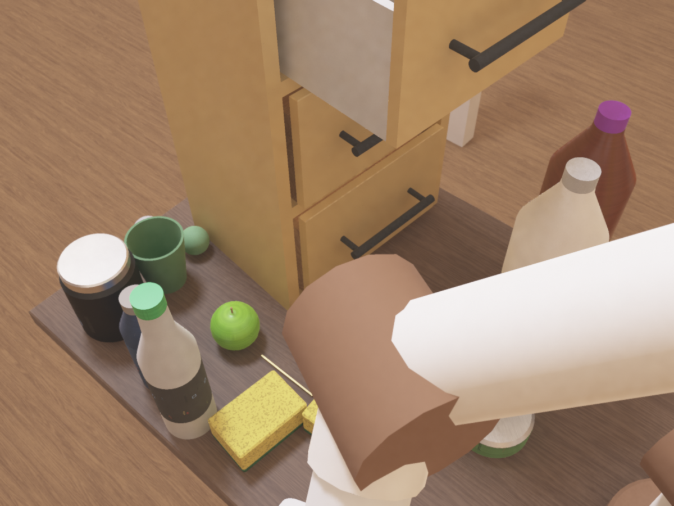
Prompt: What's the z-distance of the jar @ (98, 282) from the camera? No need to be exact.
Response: 77 centimetres

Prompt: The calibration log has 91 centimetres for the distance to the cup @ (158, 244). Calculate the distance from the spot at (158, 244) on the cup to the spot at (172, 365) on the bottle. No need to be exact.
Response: 28 centimetres

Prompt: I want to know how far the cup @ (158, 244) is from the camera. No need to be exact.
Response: 91 centimetres

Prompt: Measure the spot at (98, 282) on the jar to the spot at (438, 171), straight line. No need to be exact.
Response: 47 centimetres

